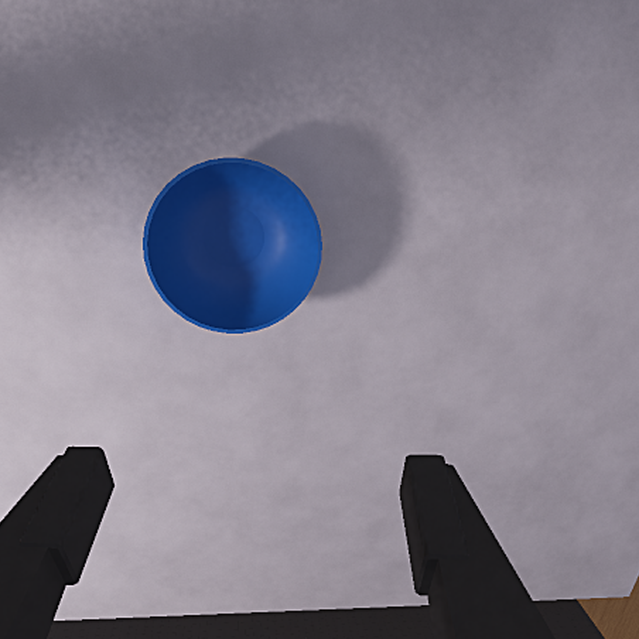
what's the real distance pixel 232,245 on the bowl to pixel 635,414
438 mm
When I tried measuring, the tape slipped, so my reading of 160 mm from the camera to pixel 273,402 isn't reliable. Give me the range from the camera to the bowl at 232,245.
407 mm
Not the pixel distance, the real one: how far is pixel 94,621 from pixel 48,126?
585 mm
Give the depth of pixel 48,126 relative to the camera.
361 mm
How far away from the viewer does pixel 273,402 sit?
468 mm
